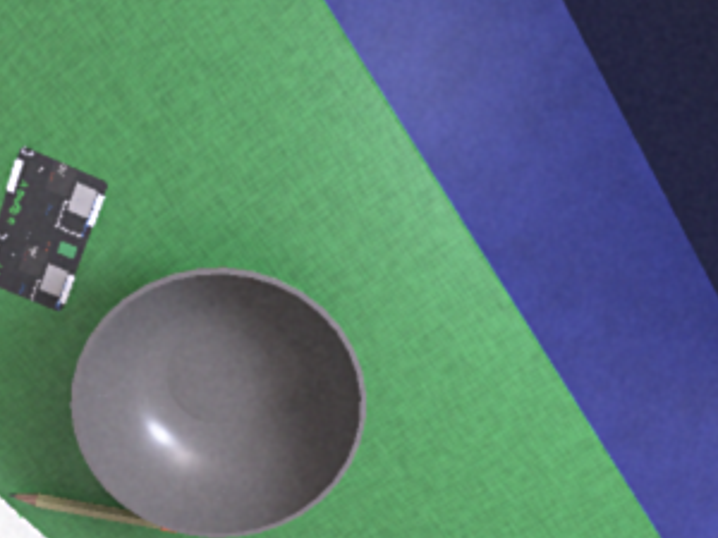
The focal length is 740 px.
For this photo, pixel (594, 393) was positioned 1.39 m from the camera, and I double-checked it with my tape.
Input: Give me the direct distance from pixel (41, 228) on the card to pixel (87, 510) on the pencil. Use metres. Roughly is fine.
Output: approx. 0.21 m
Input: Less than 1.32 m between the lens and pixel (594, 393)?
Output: no
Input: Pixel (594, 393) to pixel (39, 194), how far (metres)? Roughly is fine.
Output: approx. 1.14 m
